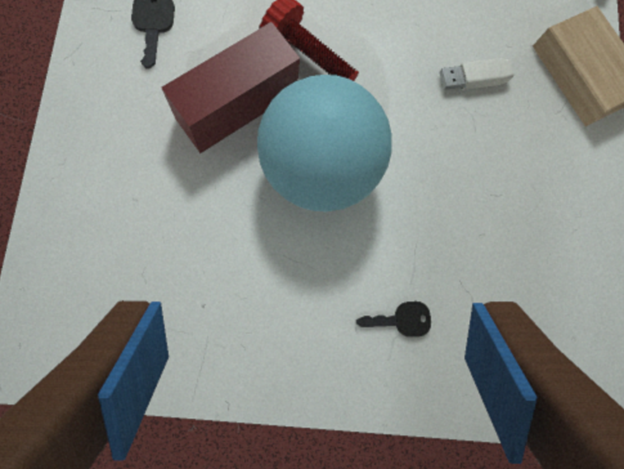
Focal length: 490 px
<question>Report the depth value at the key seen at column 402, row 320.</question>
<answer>258 mm</answer>
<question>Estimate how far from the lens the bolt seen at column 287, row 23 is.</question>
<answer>270 mm</answer>
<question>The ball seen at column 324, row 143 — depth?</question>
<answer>210 mm</answer>
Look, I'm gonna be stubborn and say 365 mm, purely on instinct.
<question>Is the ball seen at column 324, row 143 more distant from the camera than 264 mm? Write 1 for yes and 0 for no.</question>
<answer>0</answer>
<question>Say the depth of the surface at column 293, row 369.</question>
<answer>251 mm</answer>
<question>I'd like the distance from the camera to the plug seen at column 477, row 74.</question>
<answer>284 mm</answer>
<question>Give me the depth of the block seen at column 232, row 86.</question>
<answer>242 mm</answer>
